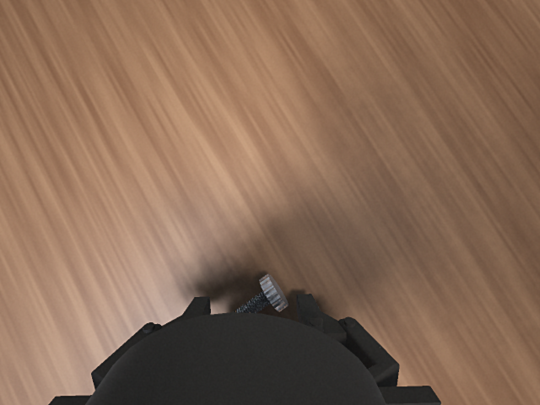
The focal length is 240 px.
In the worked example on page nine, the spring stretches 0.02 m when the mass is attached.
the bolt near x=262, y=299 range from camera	0.12 m.
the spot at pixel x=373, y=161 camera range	0.14 m.
